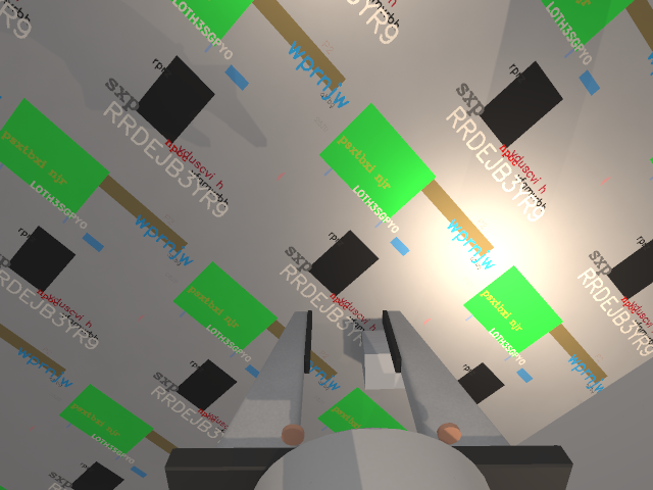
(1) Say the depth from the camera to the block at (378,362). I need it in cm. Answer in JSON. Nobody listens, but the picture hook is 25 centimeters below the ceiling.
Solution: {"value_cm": 31.3}
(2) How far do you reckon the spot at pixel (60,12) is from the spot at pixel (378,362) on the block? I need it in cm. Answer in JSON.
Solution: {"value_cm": 33.9}
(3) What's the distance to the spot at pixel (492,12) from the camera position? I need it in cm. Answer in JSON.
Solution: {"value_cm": 26.1}
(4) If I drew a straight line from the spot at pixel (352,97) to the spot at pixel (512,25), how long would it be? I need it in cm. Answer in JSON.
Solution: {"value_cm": 11.7}
